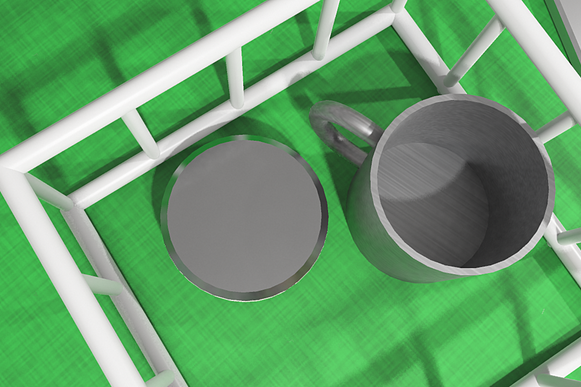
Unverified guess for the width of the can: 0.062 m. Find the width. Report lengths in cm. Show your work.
Depth ≈ 31.2 cm
Edge pixels: (185, 159), (303, 276)
Apparent size = sqrt((303 - 185)^2 + (276 - 159)^2) = 166 px
Focal length ≈ 620 px
Actual size = depth * apparent size / focal length = 31.2 * 166 / 620 = 8.4 cm
